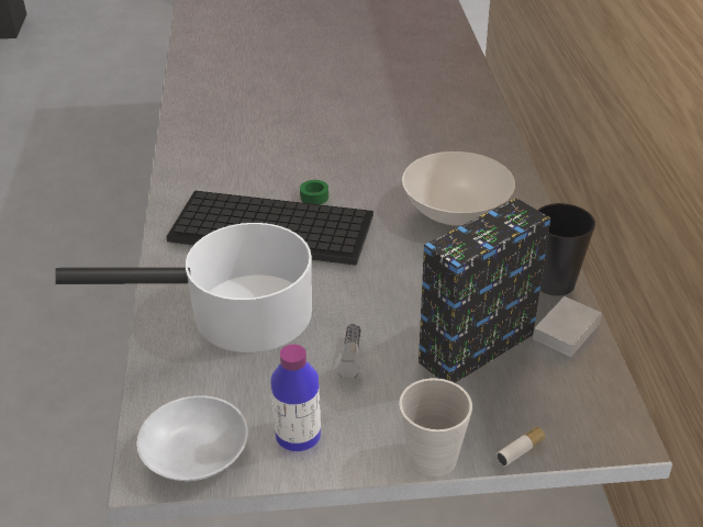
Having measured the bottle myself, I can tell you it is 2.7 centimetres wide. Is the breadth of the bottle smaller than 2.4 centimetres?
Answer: no
